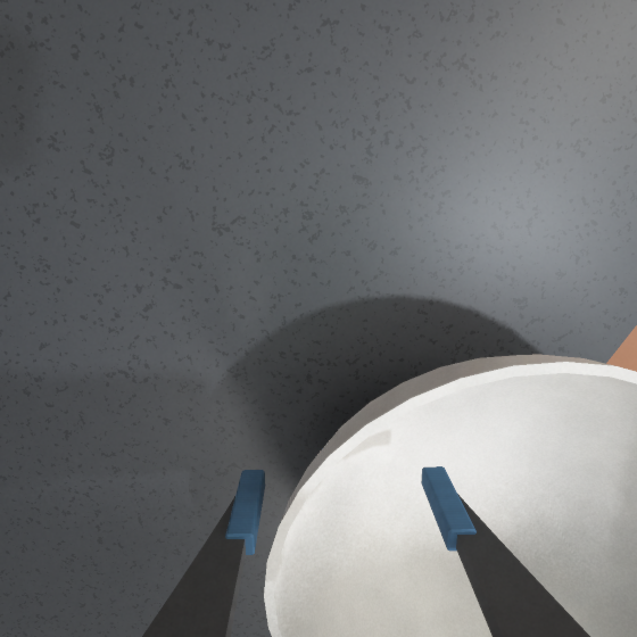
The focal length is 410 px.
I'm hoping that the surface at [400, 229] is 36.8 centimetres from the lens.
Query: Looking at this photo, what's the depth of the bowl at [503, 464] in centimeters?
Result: 17 cm.
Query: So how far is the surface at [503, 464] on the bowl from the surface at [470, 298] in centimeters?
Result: 7.3 cm.
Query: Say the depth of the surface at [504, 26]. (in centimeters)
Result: 12.5 cm.
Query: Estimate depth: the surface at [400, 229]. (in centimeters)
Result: 14.2 cm.
